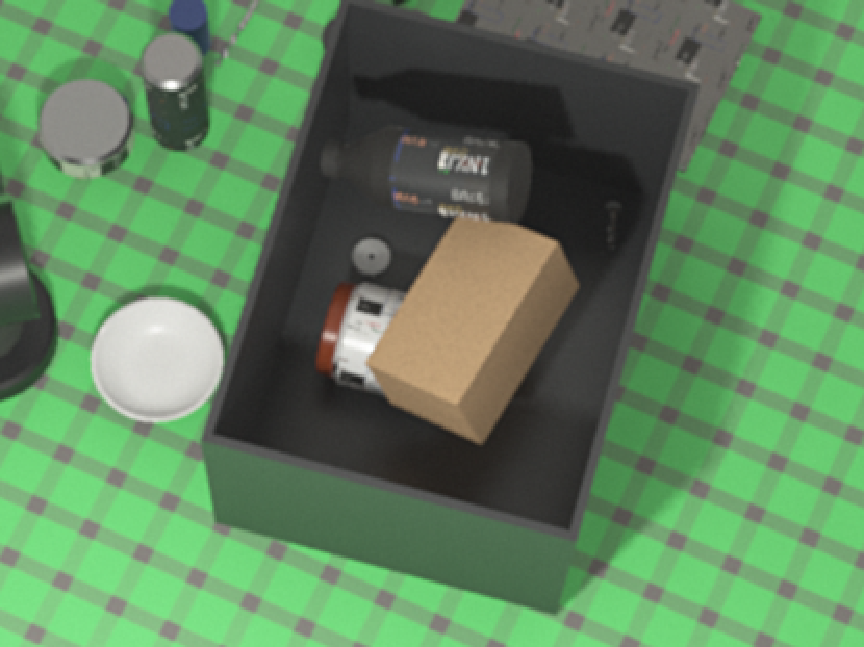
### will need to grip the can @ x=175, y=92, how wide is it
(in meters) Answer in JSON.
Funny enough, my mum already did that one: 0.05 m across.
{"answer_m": 0.05}

